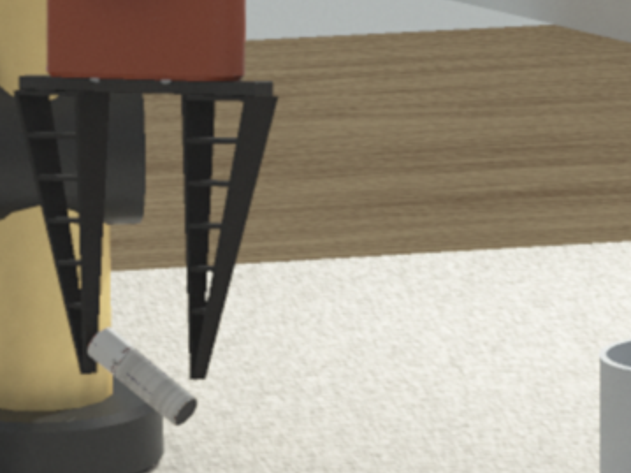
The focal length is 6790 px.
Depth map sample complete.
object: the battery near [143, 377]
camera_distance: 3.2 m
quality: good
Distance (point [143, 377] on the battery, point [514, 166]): 5.1 m
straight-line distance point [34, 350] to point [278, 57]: 5.1 m
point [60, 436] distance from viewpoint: 3.8 m
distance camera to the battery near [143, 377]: 3.2 m
